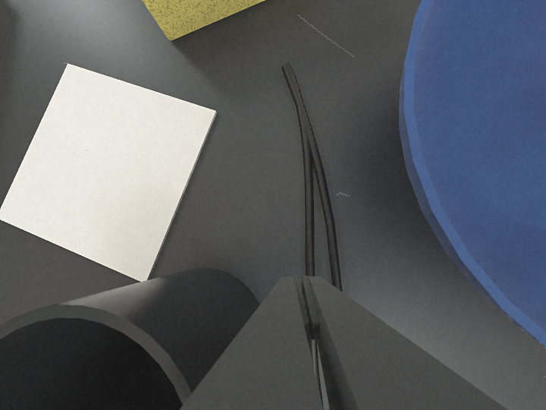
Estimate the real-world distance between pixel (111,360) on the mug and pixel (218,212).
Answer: 8.6 cm.
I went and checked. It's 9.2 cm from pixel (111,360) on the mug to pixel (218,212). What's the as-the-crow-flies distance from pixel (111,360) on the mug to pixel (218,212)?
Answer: 9.2 cm.
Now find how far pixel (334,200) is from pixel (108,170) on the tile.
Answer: 14.7 cm.
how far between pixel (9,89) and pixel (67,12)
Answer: 7.1 cm.
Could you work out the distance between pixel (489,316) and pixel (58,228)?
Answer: 26.1 cm.
